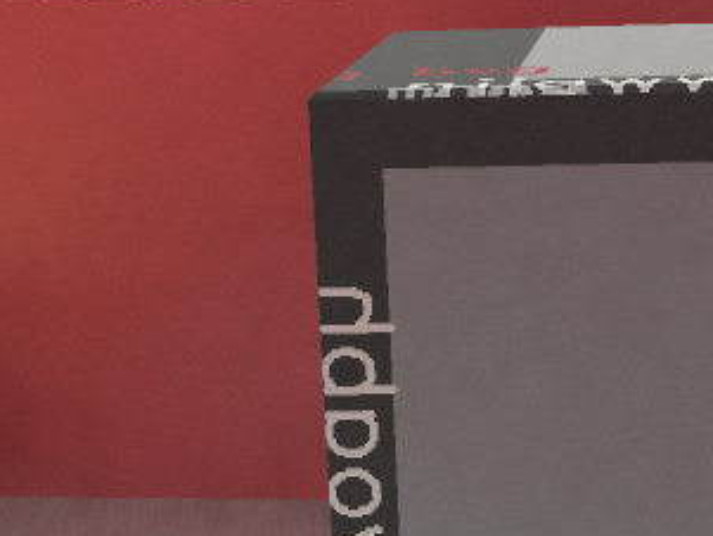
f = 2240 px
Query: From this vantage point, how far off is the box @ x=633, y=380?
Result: approx. 234 mm
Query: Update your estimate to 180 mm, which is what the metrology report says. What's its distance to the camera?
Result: 180 mm
